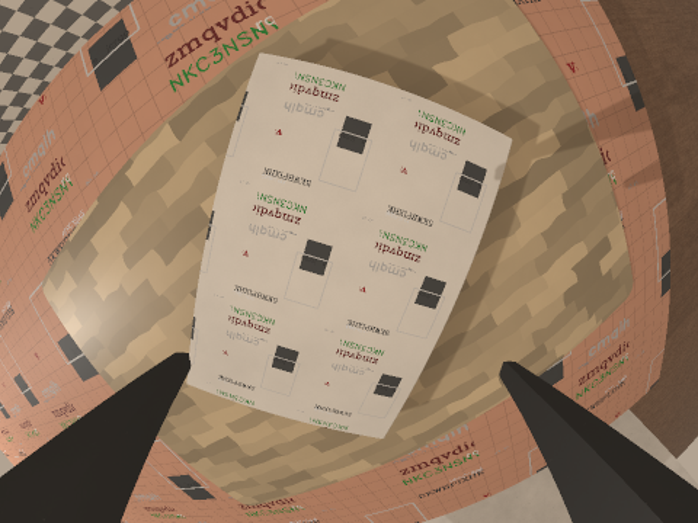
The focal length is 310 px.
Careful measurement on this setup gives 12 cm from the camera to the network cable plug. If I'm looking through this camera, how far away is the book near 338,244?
17.2 cm.

